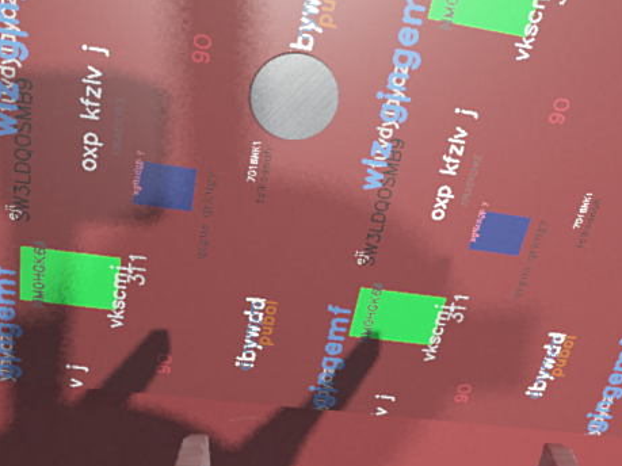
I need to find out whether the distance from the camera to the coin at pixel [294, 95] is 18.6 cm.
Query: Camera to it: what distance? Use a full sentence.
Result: The coin at pixel [294, 95] has a depth from the camera of 14.8 cm.
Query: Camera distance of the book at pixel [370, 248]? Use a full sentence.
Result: The depth of the book at pixel [370, 248] is 16.8 cm.
